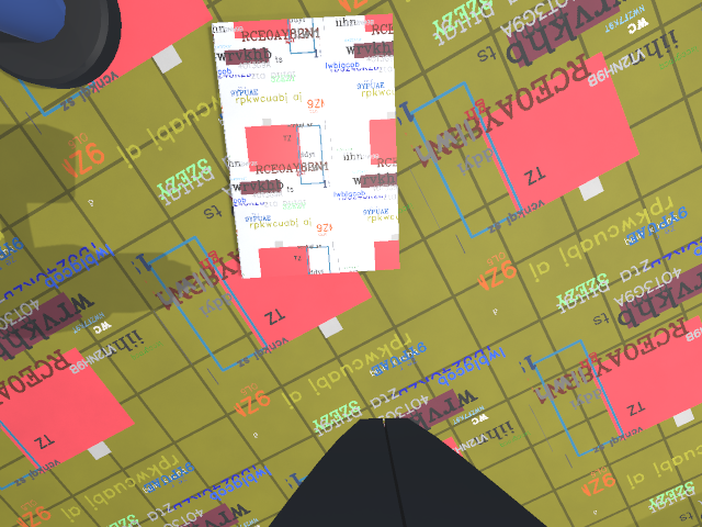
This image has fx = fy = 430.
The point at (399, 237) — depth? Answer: 33.1 cm
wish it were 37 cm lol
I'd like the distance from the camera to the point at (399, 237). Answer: 33.1 cm
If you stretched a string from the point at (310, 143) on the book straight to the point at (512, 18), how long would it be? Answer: 16.2 cm
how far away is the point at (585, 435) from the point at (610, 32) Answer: 32.1 cm
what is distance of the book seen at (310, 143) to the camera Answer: 30.3 cm
